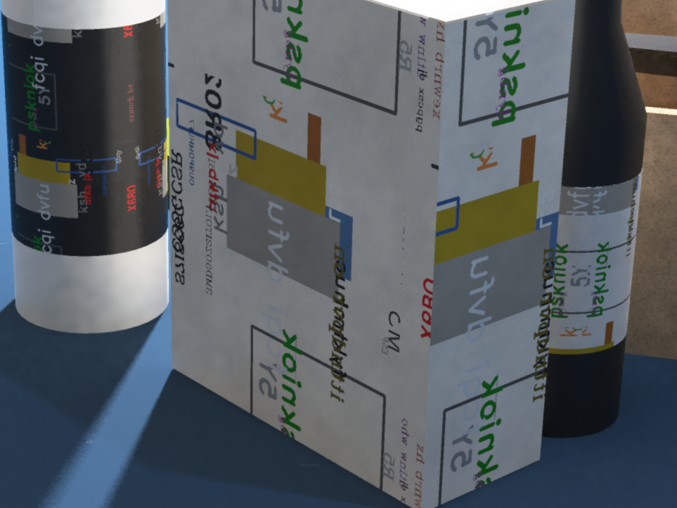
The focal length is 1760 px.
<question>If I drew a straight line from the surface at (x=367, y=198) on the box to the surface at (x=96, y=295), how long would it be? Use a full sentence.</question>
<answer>A straight line from the surface at (x=367, y=198) on the box to the surface at (x=96, y=295) would be 209 mm long.</answer>
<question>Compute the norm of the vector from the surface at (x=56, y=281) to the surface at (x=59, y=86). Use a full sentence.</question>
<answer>Measured in 3D, the distance from the surface at (x=56, y=281) to the surface at (x=59, y=86) is 97 mm.</answer>
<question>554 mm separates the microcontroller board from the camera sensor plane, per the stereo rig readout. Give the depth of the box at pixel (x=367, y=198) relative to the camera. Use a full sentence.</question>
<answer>The camera sees the box at pixel (x=367, y=198) at a depth of 676 mm.</answer>
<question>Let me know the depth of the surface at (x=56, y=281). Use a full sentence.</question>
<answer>Relative to the camera, the surface at (x=56, y=281) sits at a depth of 835 mm.</answer>
